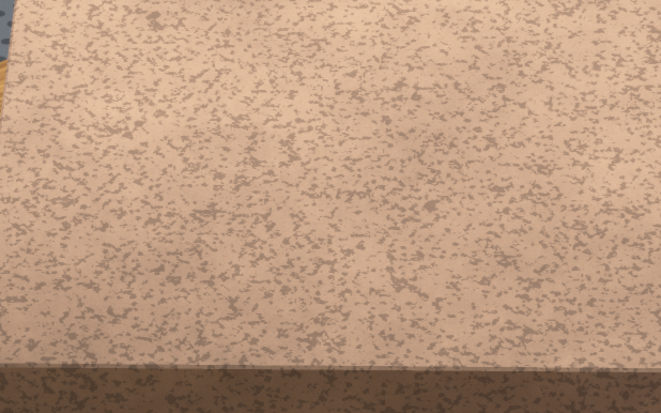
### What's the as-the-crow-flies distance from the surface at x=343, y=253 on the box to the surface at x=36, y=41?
approximately 14 cm

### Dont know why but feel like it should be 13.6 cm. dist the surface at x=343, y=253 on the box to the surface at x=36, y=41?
approximately 14 cm

